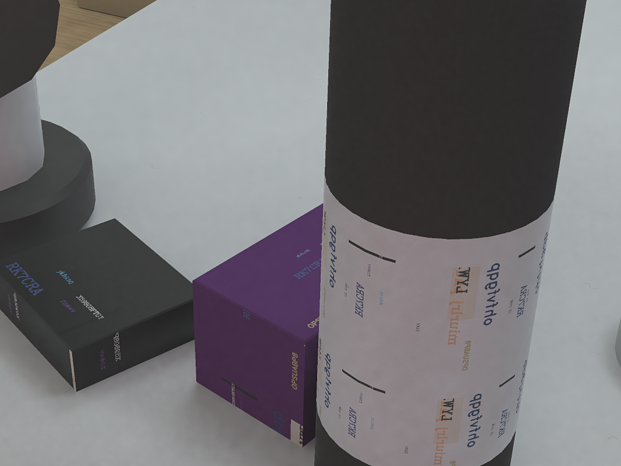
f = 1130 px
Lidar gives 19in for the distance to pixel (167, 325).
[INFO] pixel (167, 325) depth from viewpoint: 19in
